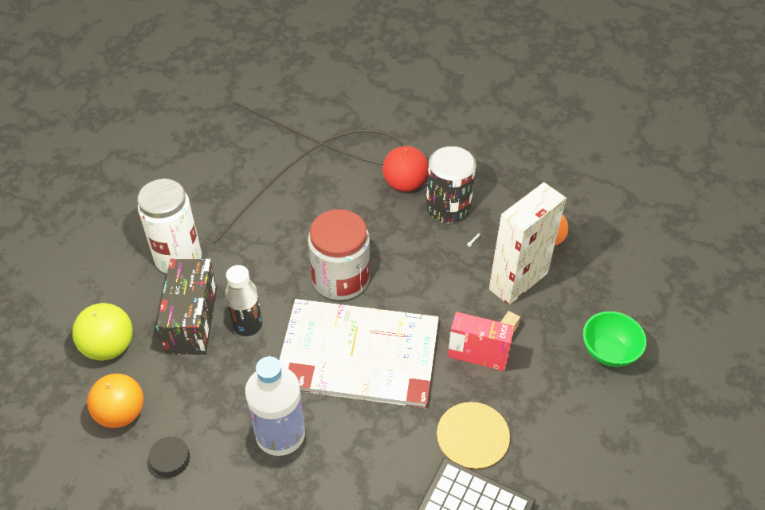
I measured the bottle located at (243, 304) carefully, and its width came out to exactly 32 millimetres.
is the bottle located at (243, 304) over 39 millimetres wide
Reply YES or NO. NO
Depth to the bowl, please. 987 millimetres
